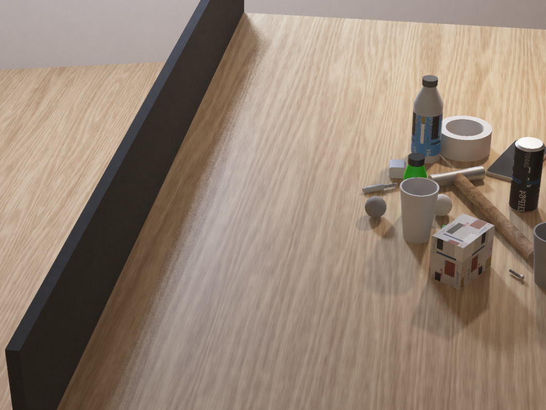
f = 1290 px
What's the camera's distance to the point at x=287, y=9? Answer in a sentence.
I'd estimate 521 cm.
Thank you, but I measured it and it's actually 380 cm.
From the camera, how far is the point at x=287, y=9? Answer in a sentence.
The camera is 380 cm from the point at x=287, y=9.
